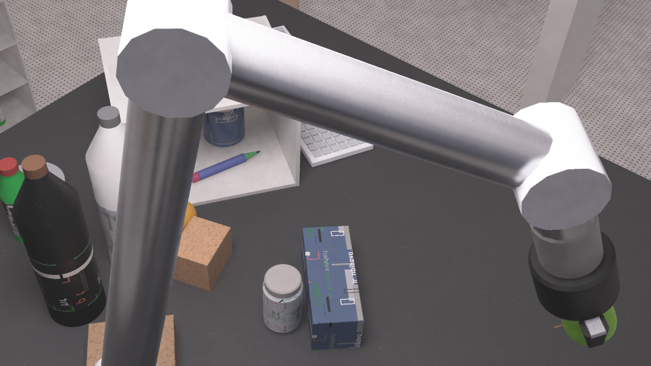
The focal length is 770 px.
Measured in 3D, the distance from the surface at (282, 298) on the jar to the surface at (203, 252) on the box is 16 centimeters.
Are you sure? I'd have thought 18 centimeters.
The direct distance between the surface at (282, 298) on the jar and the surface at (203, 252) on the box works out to 16 centimeters.
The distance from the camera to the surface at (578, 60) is 285 centimeters.
